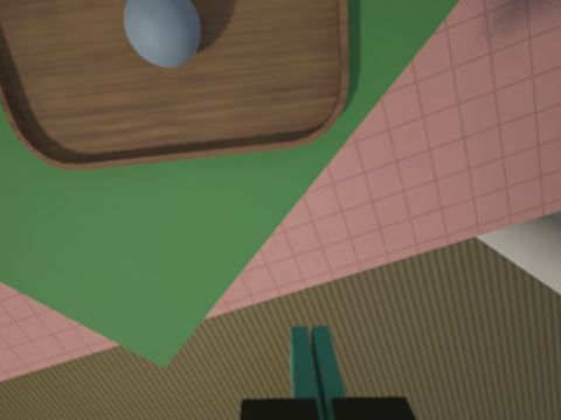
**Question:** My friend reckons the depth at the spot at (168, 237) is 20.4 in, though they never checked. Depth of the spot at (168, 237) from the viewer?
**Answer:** 9.8 in

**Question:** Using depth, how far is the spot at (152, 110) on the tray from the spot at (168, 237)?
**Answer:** 4 in

